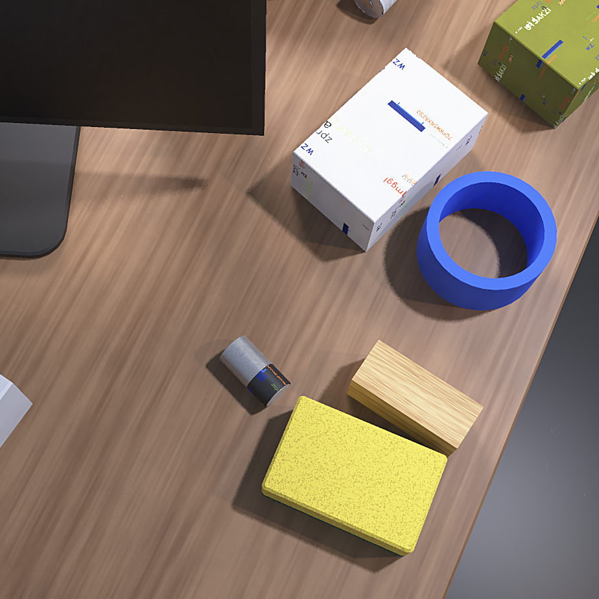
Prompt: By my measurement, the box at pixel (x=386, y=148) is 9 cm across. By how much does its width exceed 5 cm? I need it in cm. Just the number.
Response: 4

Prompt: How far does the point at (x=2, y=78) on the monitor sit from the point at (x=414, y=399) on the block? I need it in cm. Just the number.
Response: 35

